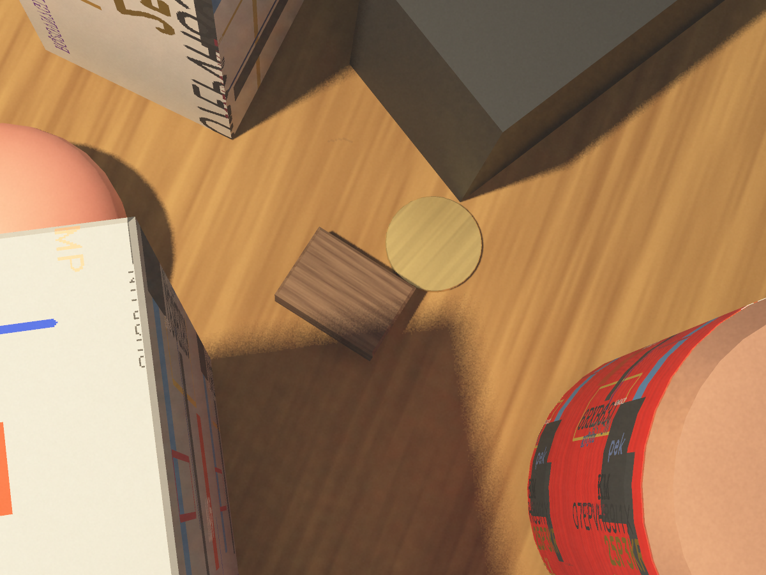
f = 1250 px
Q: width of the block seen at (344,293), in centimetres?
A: 2.8 centimetres
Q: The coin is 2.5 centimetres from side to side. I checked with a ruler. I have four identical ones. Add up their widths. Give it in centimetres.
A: 10 centimetres
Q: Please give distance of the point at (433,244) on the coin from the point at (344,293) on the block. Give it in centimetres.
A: 3 centimetres
